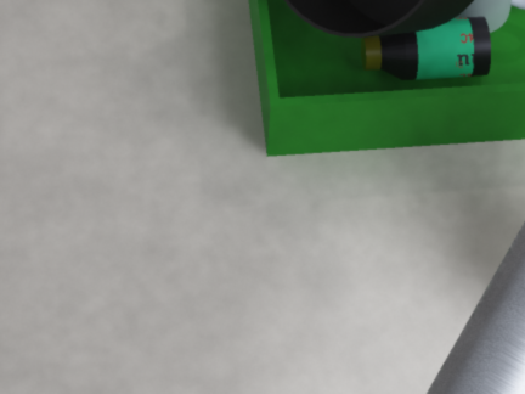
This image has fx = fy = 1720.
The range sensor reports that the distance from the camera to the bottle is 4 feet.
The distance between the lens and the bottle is 4 feet.
